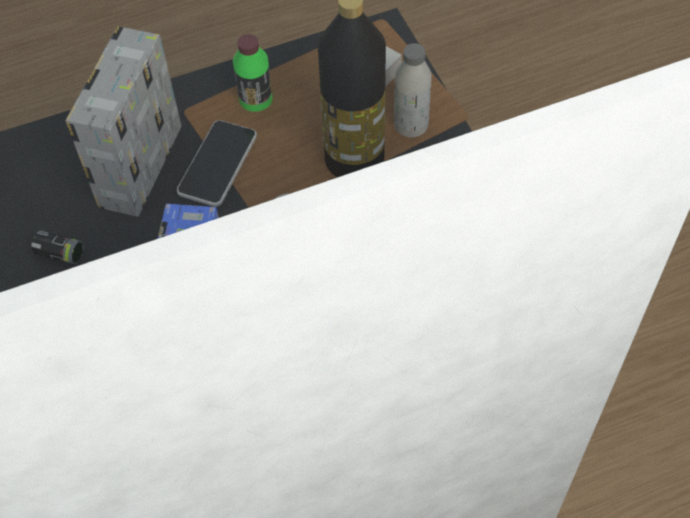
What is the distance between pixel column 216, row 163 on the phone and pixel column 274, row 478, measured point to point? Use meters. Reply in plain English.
About 0.52 m.
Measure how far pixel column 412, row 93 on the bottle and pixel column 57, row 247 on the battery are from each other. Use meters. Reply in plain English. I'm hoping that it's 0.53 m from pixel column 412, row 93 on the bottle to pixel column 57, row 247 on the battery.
0.54 m
